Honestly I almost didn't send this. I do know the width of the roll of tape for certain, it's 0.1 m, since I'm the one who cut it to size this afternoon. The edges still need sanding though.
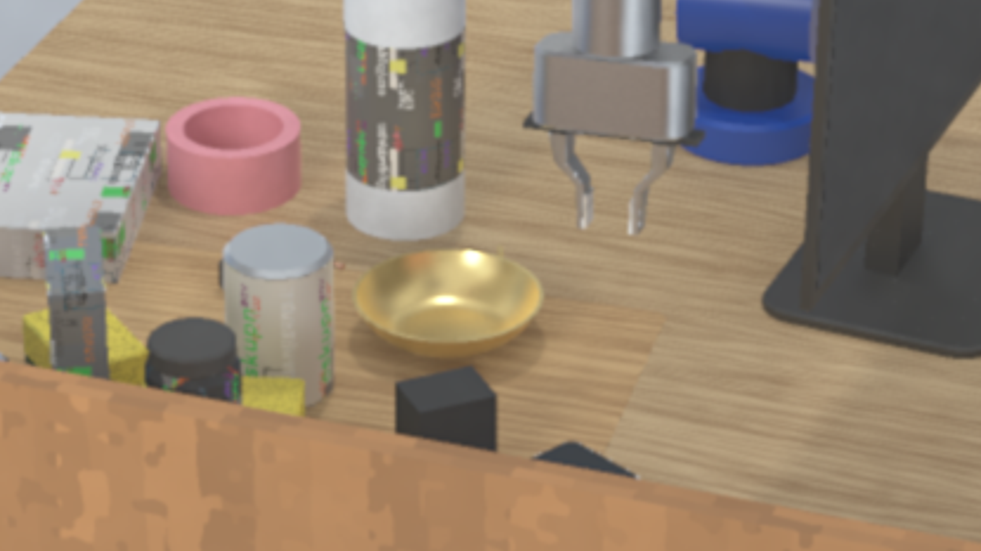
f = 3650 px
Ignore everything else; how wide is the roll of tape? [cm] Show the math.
Real size = 10.0 cm, as given
There's nothing to calculate: the width is 10.0 cm.
